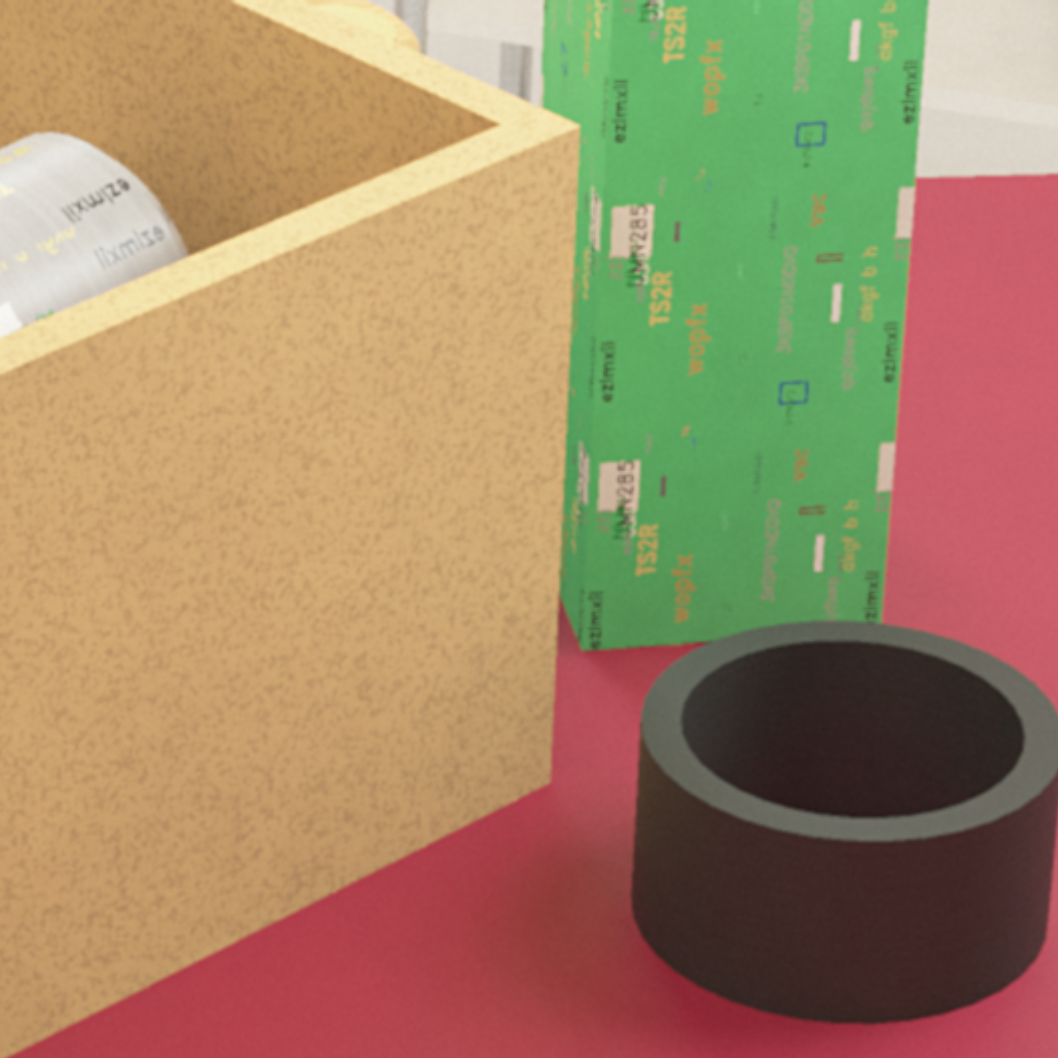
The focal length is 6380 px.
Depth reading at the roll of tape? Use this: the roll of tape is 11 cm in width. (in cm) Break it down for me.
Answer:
Real size = 11.0 cm (your figure)
Endpoints: (637, 810), (1054, 834)
Size in the image = sqrt((1054 - 637)^2 + (834 - 810)^2) = 418 px
Distance from the camera = focal length * real size / size in the image = 6380 * 11.0 / 418 = 167.9 cm
